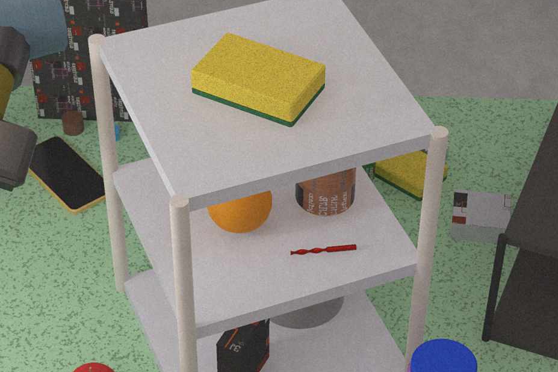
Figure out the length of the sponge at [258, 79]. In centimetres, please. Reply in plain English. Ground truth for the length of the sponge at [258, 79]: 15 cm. 15 cm end to end.
